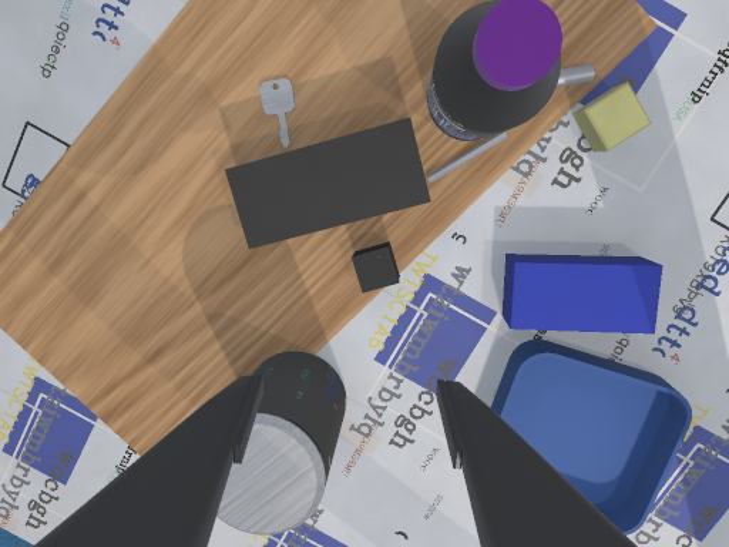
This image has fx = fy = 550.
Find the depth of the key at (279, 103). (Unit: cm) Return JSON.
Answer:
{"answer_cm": 36.4}
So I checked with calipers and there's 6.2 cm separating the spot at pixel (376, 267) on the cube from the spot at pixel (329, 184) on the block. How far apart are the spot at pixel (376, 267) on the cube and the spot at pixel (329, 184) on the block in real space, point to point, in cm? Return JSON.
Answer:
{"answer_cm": 6.2}
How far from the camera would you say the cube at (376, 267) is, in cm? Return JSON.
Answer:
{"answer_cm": 35.6}
